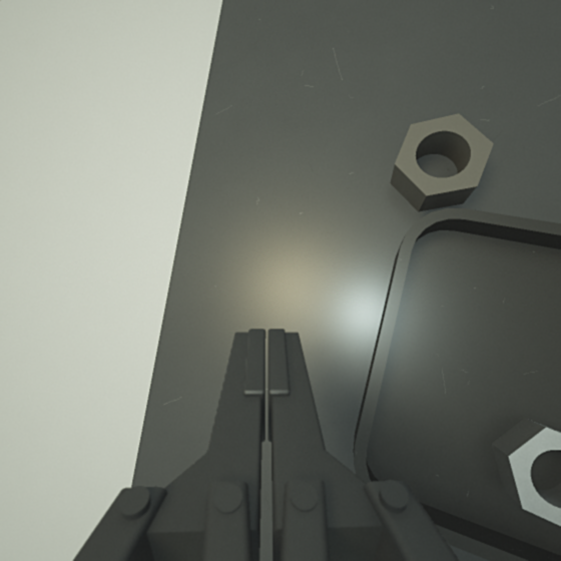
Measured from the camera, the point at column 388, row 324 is 14.9 cm away.
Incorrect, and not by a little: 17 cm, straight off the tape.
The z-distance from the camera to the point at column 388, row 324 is 17 cm.
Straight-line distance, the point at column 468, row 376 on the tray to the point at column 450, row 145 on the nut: 13 cm.
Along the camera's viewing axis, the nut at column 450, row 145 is 19.1 cm out.
